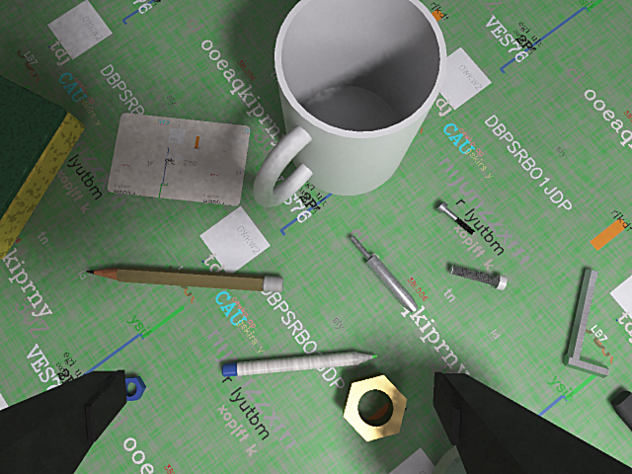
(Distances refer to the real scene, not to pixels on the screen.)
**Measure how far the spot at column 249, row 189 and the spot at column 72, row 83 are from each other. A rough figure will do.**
About 14cm.

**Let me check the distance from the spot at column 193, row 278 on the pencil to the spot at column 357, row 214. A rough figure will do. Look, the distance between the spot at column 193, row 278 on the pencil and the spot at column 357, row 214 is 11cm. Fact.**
11cm.

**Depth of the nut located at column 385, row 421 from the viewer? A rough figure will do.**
About 27cm.

